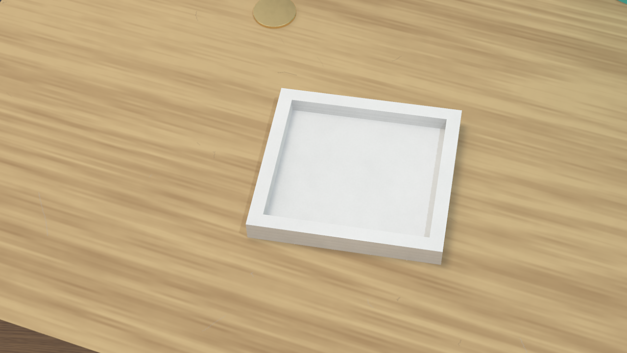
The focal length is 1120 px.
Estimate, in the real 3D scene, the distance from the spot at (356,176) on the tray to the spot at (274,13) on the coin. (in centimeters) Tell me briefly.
About 11.9 cm apart.

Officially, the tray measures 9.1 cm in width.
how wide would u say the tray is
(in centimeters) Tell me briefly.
9.1 cm

